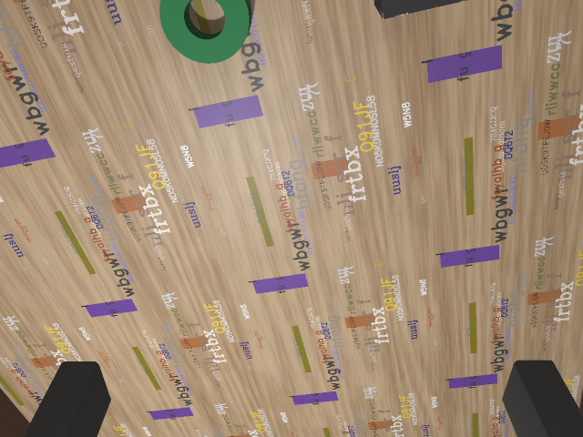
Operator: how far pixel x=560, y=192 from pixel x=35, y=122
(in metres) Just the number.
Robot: 0.503
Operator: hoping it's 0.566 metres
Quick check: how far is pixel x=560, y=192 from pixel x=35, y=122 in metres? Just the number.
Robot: 0.503
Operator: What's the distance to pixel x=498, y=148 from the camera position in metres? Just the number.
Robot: 0.451
